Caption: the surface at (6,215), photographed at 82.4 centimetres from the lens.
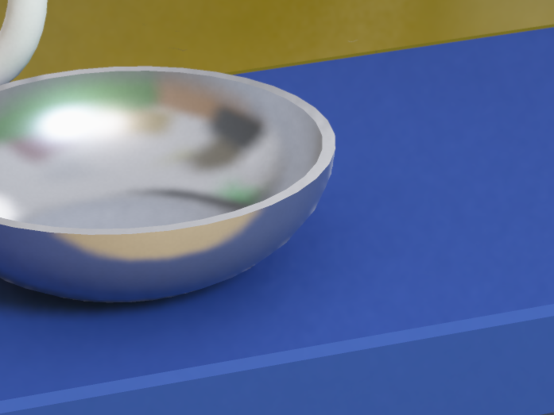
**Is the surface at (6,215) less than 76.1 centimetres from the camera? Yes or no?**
No.

